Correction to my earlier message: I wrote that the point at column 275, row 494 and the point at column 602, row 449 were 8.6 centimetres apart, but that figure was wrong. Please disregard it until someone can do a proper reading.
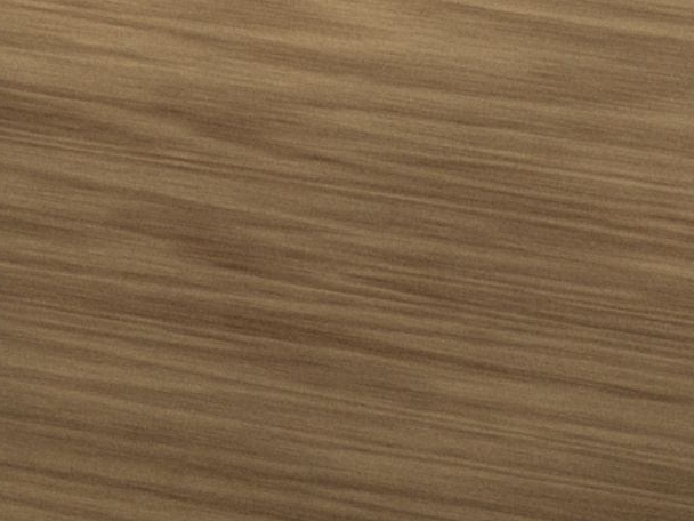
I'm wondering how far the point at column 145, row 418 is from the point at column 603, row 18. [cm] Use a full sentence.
The direct distance between the point at column 603, row 18 and the point at column 145, row 418 works out to 17.7 centimetres.

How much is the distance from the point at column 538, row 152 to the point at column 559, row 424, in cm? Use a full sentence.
Between the point at column 538, row 152 and the point at column 559, row 424, the distance is 8.3 centimetres.

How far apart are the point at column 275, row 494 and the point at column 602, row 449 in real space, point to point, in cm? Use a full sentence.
The straight-line distance between the point at column 275, row 494 and the point at column 602, row 449 is 8.5 centimetres.

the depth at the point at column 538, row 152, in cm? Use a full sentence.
The point at column 538, row 152 sits 47.8 centimetres from the camera.

